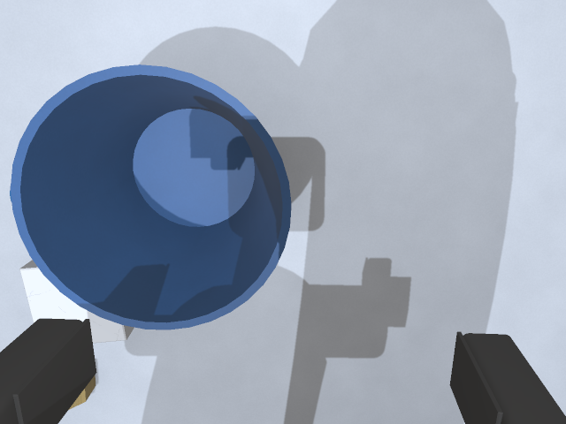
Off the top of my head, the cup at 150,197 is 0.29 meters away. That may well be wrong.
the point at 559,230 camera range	0.238 meters
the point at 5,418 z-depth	0.082 meters
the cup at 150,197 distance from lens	0.229 meters
